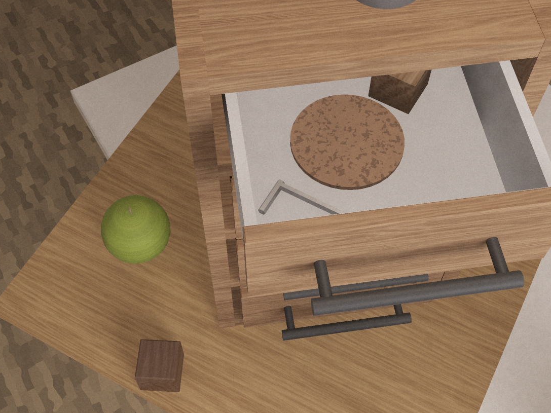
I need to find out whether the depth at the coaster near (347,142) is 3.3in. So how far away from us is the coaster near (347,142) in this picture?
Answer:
In camera coordinates, the coaster near (347,142) has a depth of 23.2in.
